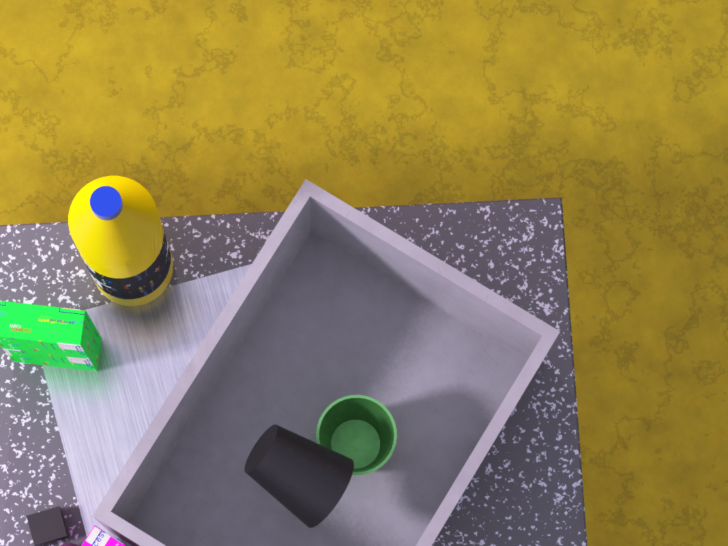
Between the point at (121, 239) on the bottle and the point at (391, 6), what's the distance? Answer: 1.23 m
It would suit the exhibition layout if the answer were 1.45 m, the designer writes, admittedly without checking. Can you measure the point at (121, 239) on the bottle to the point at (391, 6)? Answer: 1.23 m
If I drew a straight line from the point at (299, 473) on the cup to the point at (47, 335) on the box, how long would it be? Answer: 0.29 m
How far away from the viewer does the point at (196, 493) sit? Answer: 2.43 m
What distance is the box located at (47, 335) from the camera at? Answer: 2.29 m
